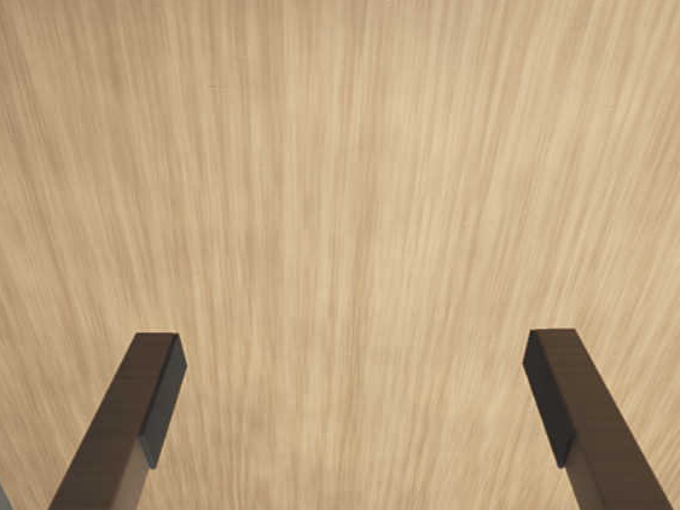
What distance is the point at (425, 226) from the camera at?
approximately 0.287 metres

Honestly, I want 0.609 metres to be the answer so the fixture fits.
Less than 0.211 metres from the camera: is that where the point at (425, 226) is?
nope

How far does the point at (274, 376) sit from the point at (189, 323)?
approximately 0.064 metres

